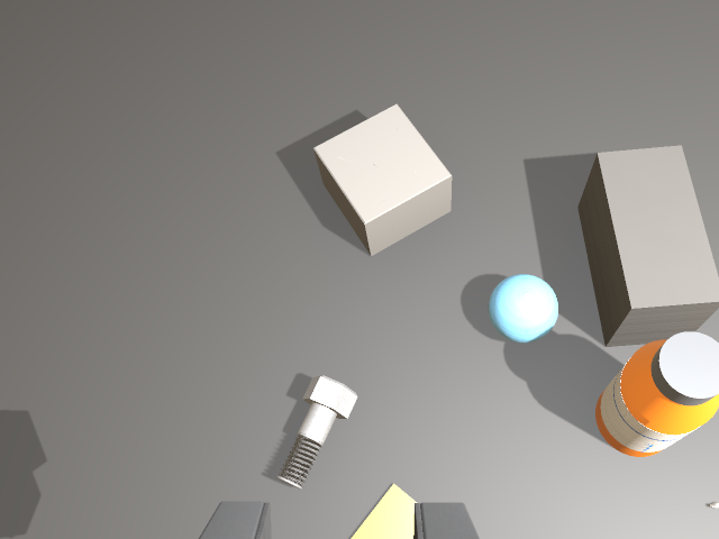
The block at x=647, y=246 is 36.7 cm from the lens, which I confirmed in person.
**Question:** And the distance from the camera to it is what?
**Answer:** From what you told me, 36.7 cm.

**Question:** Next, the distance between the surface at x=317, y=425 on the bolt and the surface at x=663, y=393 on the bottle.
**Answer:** 18 cm

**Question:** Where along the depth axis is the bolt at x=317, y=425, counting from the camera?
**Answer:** It's 39 cm away.

